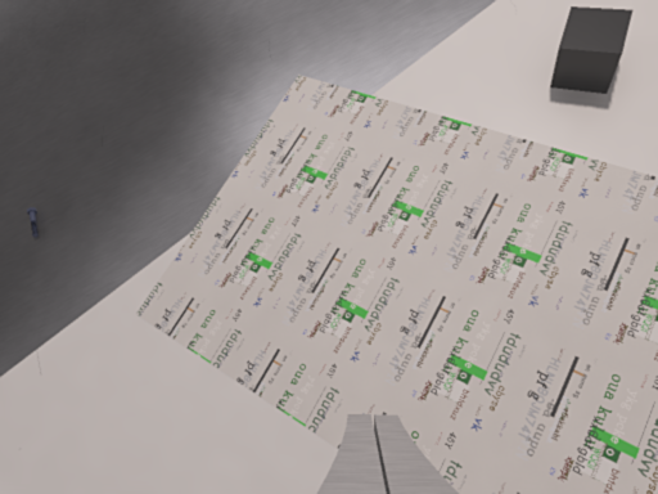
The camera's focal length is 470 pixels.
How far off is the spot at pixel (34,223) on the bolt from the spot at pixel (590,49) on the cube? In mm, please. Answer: 399
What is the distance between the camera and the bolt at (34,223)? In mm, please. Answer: 364
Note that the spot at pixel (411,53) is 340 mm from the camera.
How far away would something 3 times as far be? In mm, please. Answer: 1020
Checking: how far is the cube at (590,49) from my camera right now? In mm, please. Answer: 264
